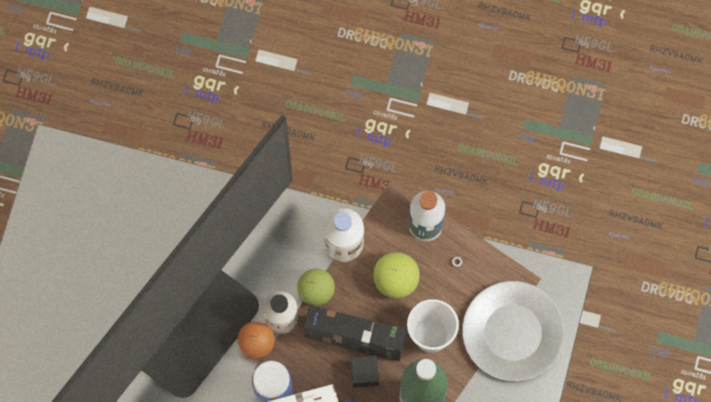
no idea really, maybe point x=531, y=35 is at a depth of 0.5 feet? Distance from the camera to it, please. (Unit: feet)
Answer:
~15.8 feet
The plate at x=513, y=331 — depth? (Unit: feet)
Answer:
~13.1 feet
